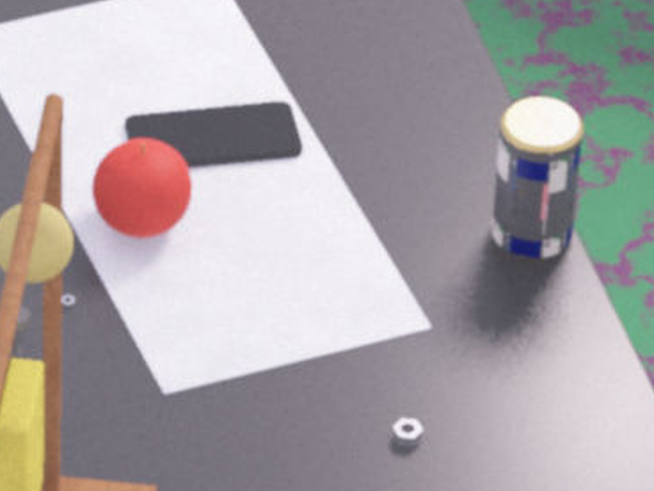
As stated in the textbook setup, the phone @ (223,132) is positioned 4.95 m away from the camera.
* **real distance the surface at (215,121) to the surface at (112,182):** 0.2 m
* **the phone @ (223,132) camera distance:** 4.95 m
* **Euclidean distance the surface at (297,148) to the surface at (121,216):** 0.22 m
